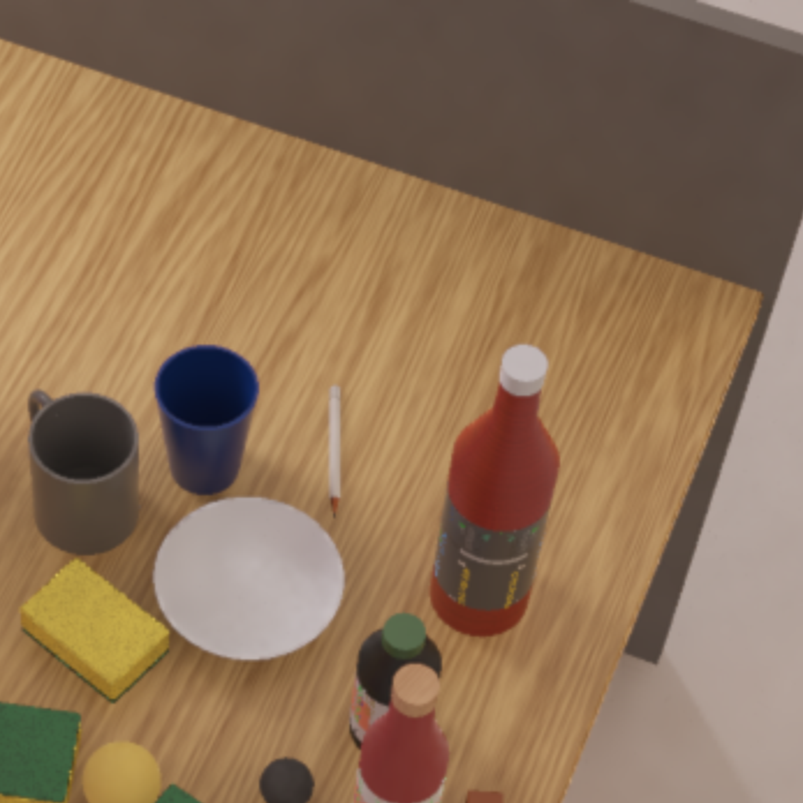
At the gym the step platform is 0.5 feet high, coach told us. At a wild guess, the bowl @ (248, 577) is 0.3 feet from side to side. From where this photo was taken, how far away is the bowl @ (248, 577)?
Approximately 6.7 feet.
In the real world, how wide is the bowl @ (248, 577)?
Approximately 0.5 feet.
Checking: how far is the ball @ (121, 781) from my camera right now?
Approximately 6.3 feet.
